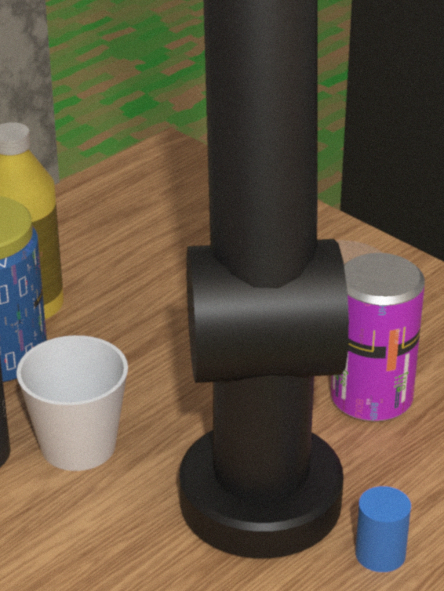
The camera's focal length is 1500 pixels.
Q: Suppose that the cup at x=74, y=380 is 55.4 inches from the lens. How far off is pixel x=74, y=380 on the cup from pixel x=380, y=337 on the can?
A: Roughly 11.3 inches.
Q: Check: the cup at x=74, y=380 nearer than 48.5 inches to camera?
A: No.
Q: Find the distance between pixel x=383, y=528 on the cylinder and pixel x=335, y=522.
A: Roughly 2.9 inches.
